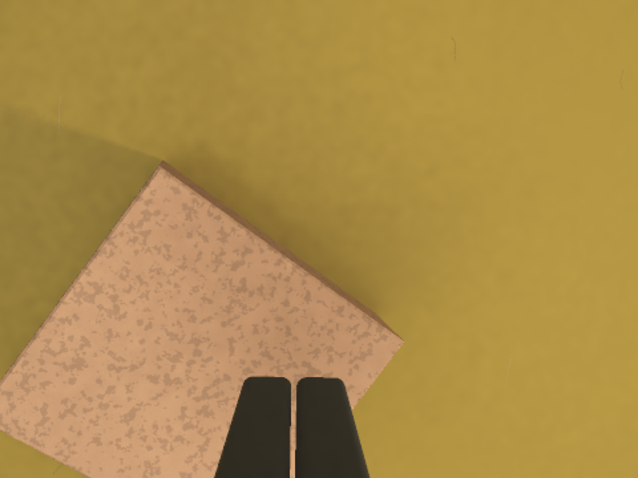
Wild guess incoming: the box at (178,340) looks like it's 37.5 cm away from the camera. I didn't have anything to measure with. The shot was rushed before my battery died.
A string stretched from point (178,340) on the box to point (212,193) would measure 5 cm.
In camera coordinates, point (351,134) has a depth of 19.9 cm.
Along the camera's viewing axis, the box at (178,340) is 16.9 cm out.
